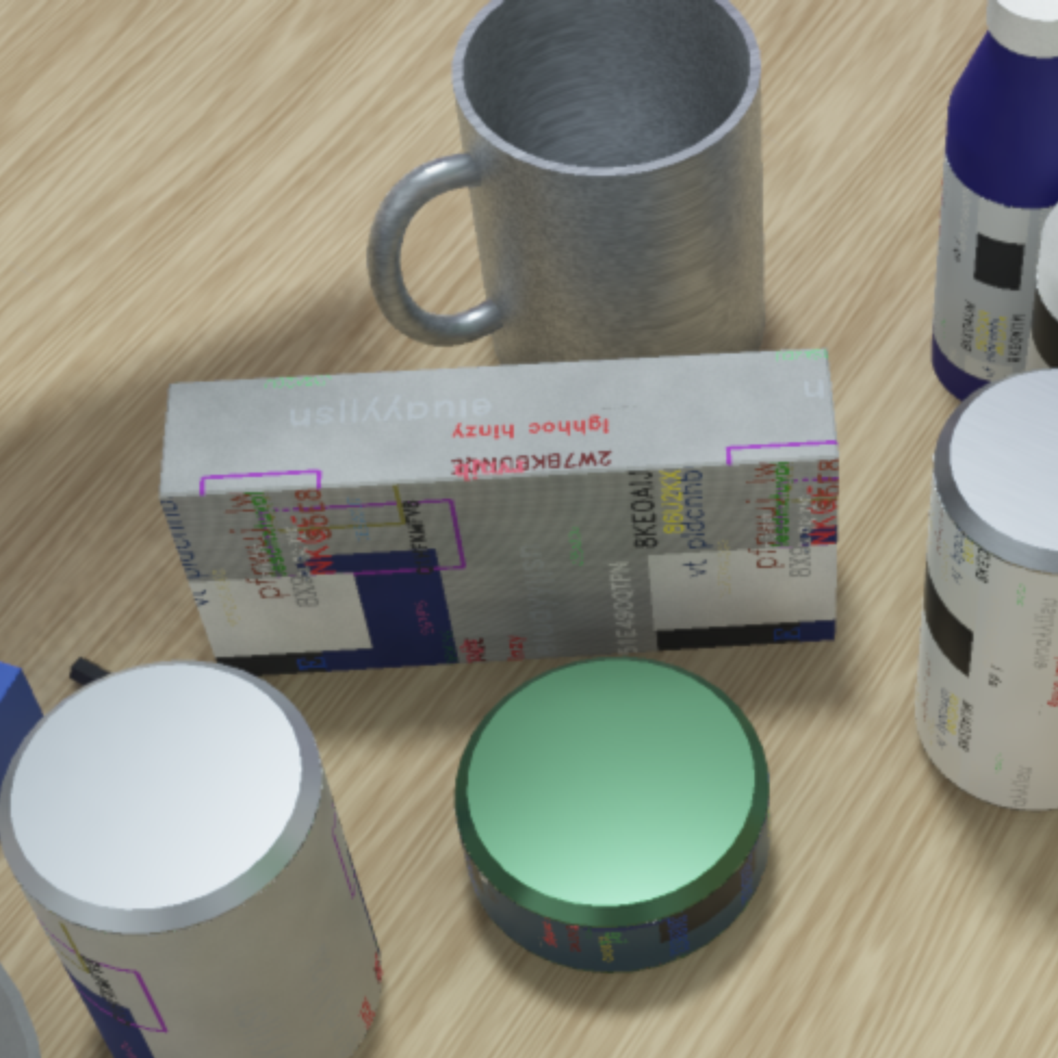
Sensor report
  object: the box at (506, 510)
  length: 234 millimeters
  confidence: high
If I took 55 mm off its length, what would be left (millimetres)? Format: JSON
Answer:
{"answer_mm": 179}
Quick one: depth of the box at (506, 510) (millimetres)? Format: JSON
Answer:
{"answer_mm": 856}
